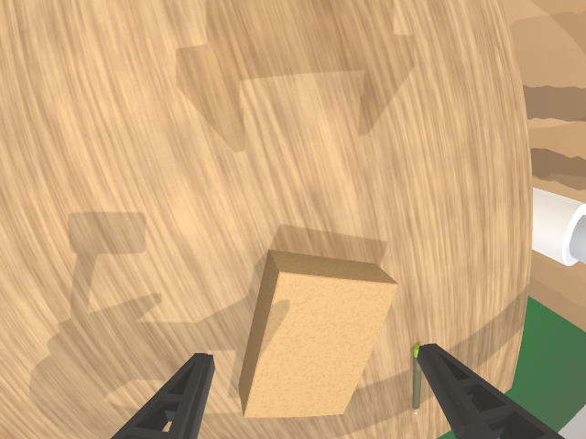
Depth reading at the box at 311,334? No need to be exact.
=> 9 inches
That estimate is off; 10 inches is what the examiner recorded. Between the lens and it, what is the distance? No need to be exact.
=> 10 inches
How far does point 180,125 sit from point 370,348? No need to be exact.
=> 10 inches
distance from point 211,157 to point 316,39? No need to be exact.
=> 5 inches
